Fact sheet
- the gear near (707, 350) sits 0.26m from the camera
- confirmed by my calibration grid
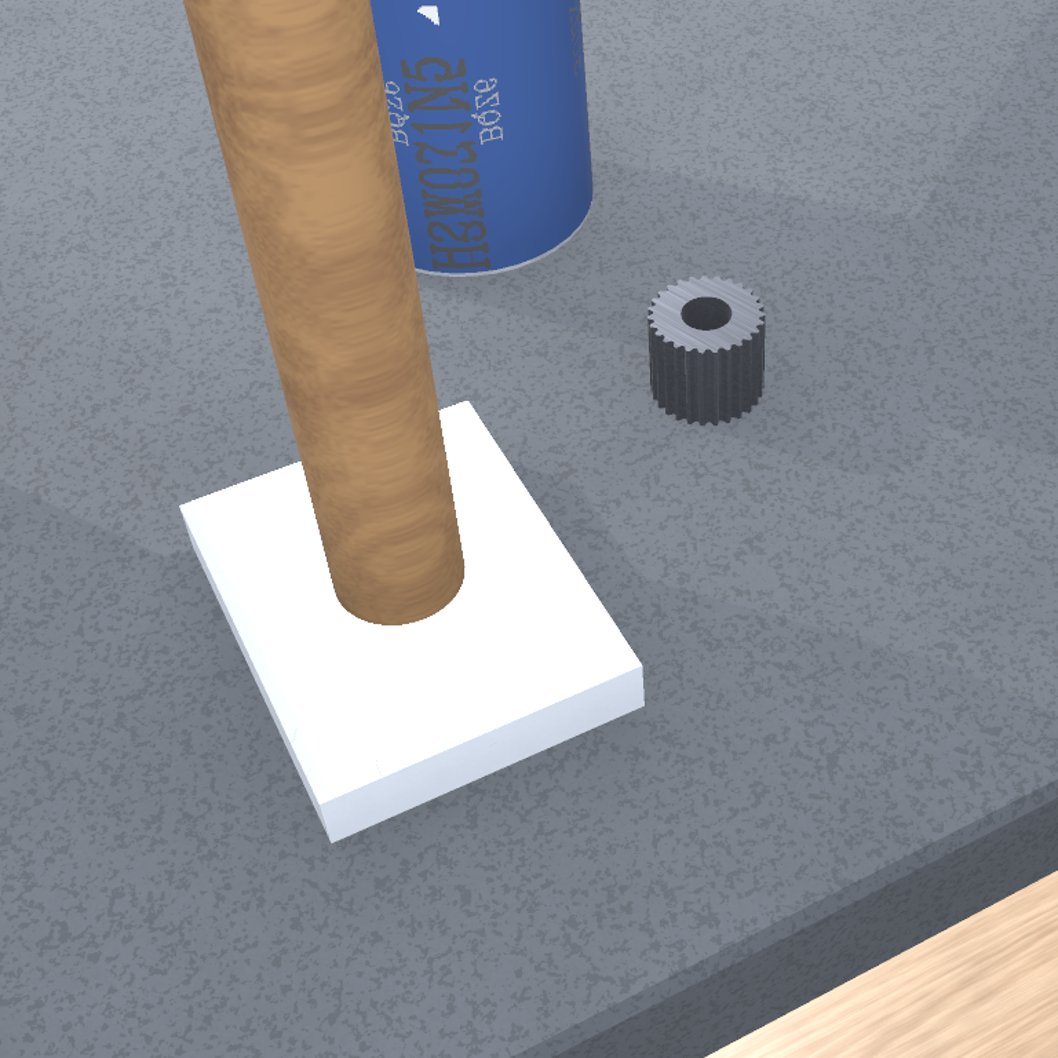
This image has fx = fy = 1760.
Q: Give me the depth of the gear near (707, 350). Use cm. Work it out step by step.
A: Distance from the camera ~ 26.0 cm, as given
There's nothing to calculate: the depth is 26.0 cm.
